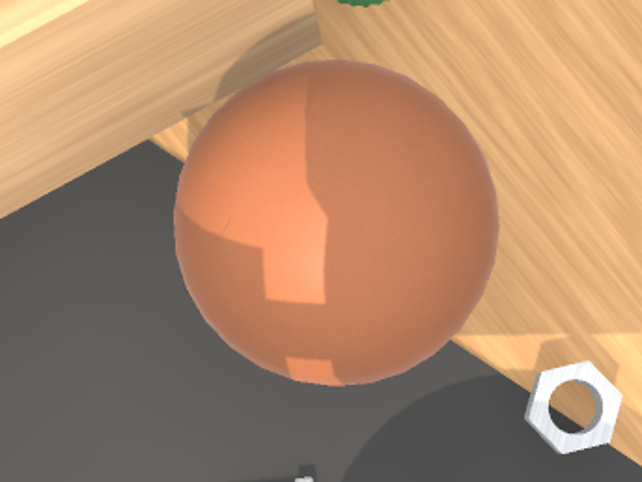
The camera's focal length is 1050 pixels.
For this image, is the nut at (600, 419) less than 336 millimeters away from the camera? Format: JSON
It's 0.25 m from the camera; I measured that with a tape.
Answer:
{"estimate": true}
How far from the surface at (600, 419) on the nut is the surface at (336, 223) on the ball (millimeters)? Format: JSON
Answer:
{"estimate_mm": 94}
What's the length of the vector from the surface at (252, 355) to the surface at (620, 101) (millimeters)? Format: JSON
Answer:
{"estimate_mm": 123}
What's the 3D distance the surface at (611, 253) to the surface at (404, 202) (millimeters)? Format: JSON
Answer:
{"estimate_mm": 89}
